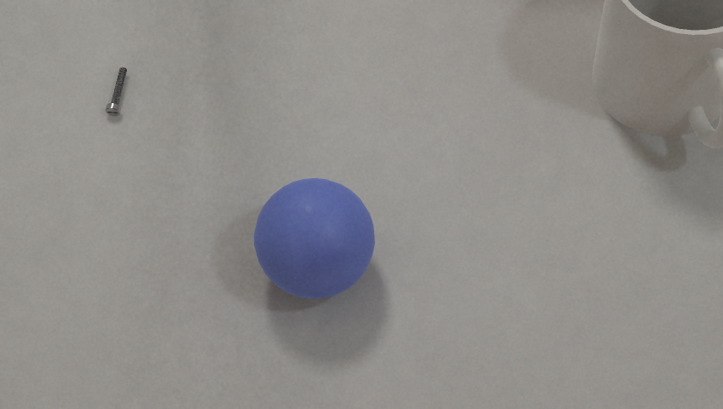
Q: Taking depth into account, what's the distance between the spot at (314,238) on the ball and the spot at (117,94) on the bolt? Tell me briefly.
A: Around 19.8 cm.
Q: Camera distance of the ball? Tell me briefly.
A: That's 62.4 cm.
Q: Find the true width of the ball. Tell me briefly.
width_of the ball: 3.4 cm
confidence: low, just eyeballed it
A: I'd say 6.5 cm.
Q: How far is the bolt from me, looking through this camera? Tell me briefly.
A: Maybe 74.7 cm.
